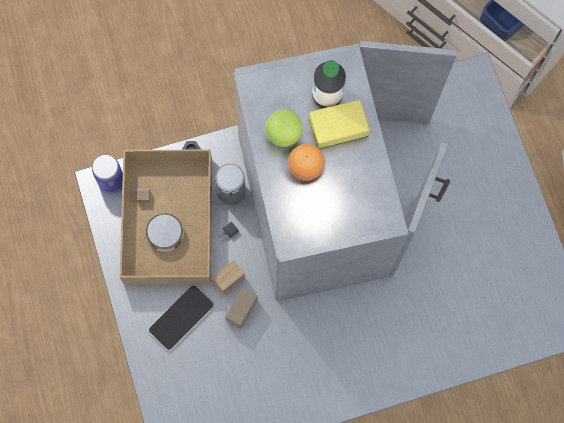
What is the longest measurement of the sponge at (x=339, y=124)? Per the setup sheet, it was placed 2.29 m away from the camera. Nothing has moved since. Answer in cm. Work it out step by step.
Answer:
Distance ≈ 229.0 cm (your figure)
Edge pixels: (312, 130), (365, 117)
Size in pixels = √((365 - 312)² + (130 - 117)²) = 55 px
Focal length ≈ 1160 px
Actual size = distance × size in pixels / focal length = 229.0 × 55 / 1160 = 10.9 cm
